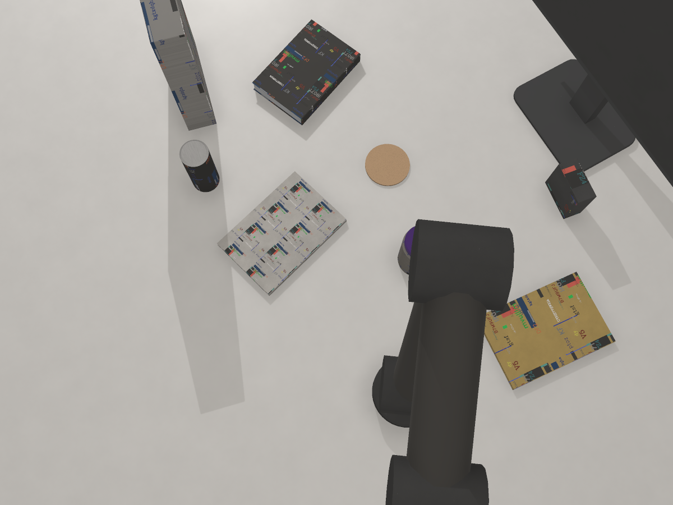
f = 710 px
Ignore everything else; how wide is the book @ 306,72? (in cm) Something like 13.7 cm.
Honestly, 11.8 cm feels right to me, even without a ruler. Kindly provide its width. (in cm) 13.7 cm, roughly.
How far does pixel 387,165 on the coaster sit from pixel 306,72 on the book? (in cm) It comes to 25.4 cm.
